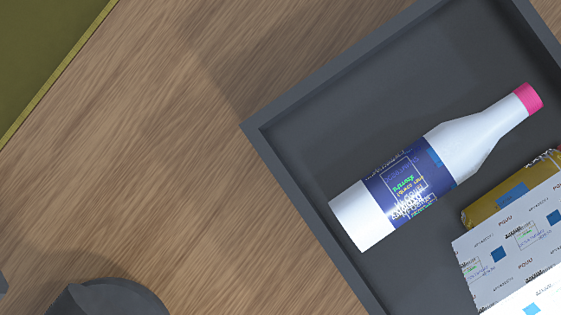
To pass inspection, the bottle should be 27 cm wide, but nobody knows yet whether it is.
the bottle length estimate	23.2 cm.
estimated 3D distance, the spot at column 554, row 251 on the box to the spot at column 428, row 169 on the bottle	16.5 cm.
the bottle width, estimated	5.7 cm.
